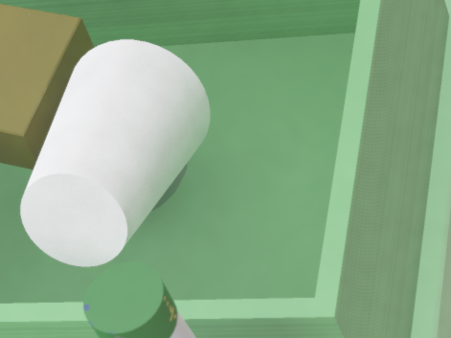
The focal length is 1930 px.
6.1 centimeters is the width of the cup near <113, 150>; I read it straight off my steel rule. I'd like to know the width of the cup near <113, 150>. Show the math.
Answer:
Physical size ≈ 6.1 cm (from the question)
So the width is 6.1 cm.
